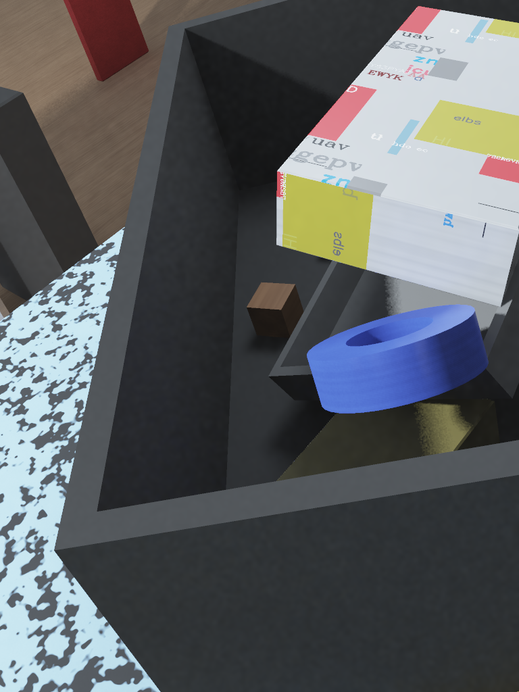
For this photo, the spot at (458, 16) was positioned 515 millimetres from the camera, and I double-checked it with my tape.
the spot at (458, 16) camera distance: 515 millimetres
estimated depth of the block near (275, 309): 543 millimetres
